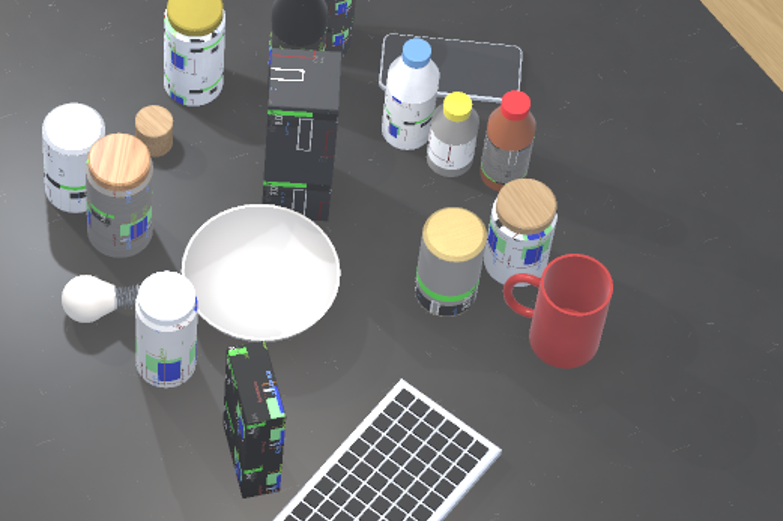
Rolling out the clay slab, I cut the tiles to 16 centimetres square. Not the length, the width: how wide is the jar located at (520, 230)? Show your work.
Distance ≈ 325.2 cm
Endpoints: (490, 225), (552, 239)
Span in the image = √((552 − 490)² + (239 − 225)²) = 64 px
Focal length ≈ 3140 px
Real span = distance × span in the image / focal length = 325.2 × 64 / 3140 = 6.6 cm
